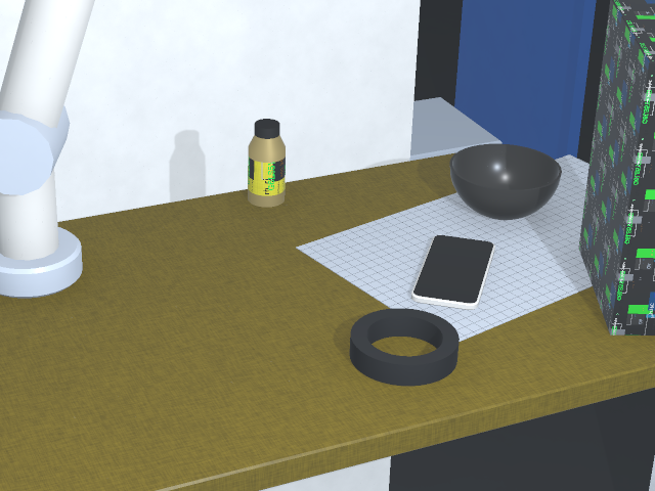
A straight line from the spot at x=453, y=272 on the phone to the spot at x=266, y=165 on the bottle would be 0.27 metres long.
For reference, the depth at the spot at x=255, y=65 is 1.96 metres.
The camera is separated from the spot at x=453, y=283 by 1.54 metres.
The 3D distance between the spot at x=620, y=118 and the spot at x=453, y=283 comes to 0.25 metres.
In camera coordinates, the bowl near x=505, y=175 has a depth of 1.75 metres.
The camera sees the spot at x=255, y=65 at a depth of 1.96 metres.
